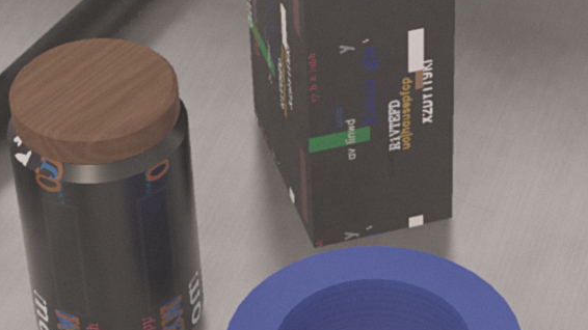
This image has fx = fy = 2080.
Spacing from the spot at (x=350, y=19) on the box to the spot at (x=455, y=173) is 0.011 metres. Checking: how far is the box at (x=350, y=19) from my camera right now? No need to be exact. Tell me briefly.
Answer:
Its depth is about 0.84 metres.
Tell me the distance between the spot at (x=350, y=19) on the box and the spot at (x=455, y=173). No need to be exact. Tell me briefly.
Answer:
That 0.011 metres doesn't fit this picture. I'd estimate 0.14 metres.
